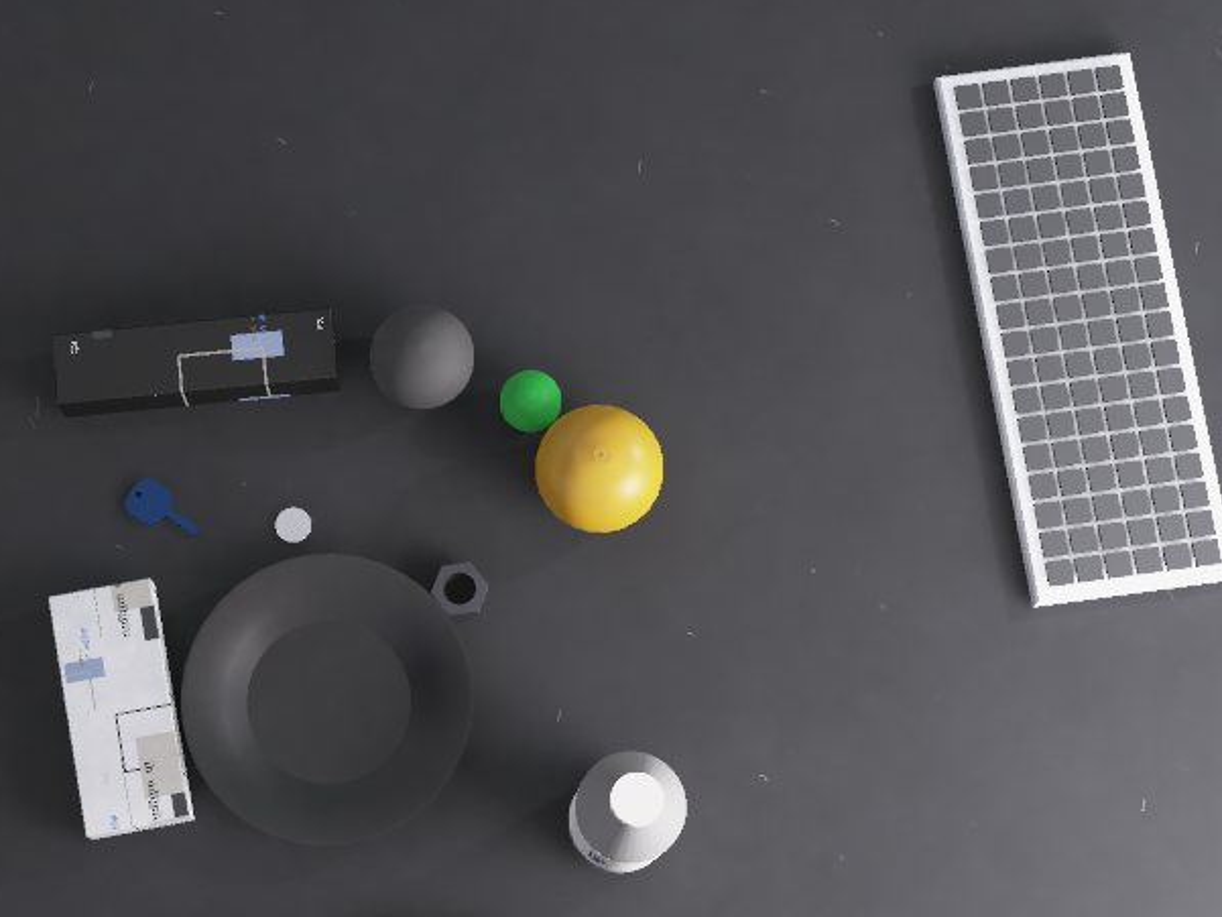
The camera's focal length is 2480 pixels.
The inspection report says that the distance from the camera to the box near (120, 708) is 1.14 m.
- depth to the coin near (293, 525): 1.18 m.
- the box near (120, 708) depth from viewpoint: 1.14 m.
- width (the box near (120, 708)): 0.05 m.
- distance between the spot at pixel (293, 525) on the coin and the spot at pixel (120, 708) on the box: 0.12 m.
